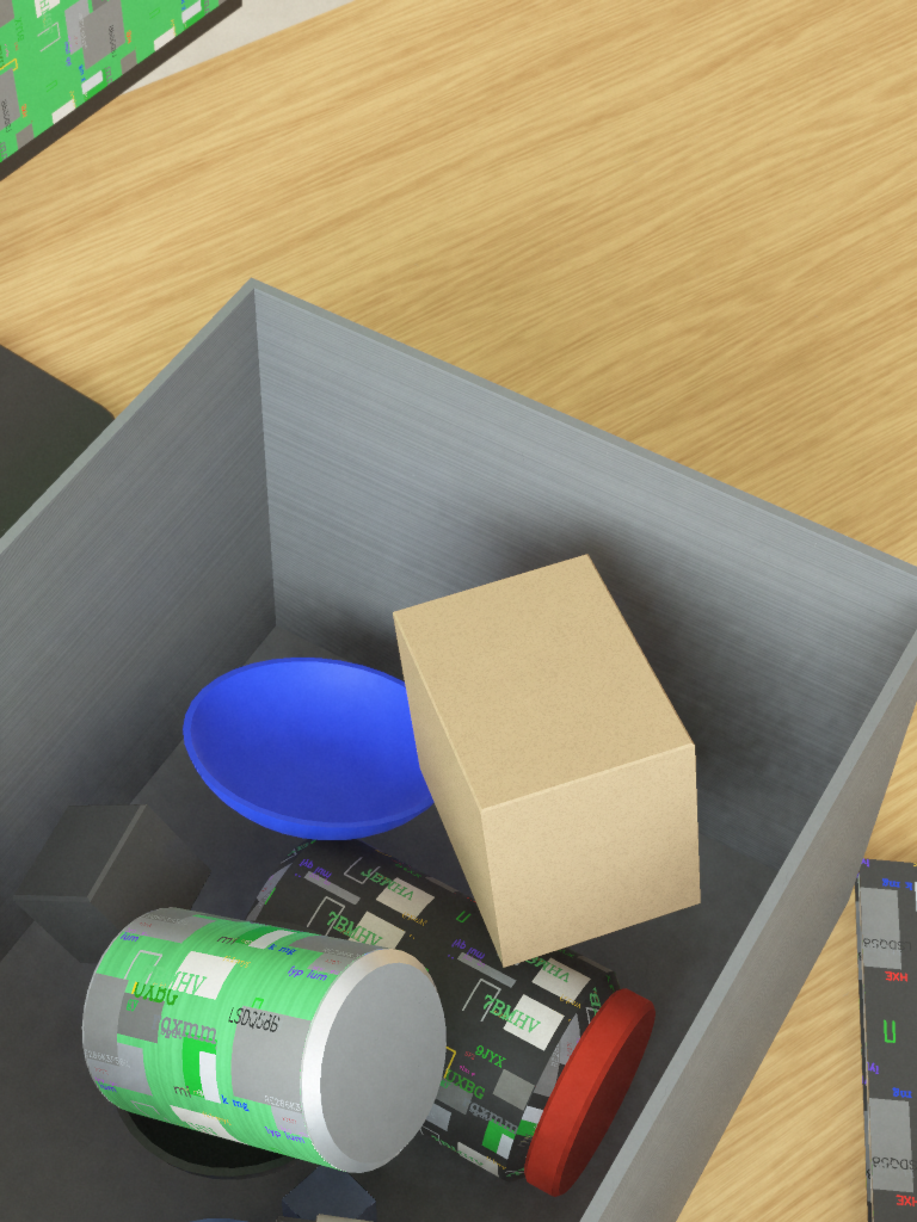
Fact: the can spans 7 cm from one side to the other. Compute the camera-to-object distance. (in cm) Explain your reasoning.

Physical span = 7.0 cm (from the question)
Edges: (242, 1142), (285, 929)
Span in pixels = √((285 - 242)² + (1142 - 929)²) = 217 px
Focal length ≈ 2090 px
Distance from the camera = focal length · physical span / span in pixels = 2090 · 7.0 / 217 = 67.4 cm
